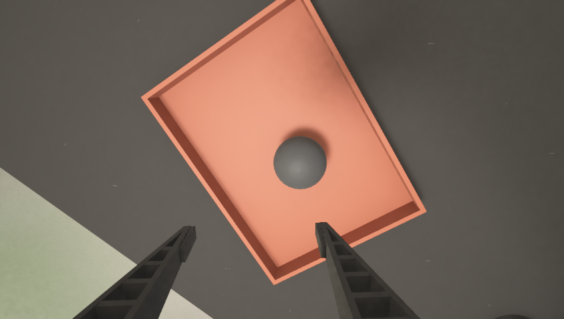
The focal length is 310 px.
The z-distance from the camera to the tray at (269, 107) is 0.4 metres.
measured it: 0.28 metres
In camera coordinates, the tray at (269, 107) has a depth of 0.28 metres.
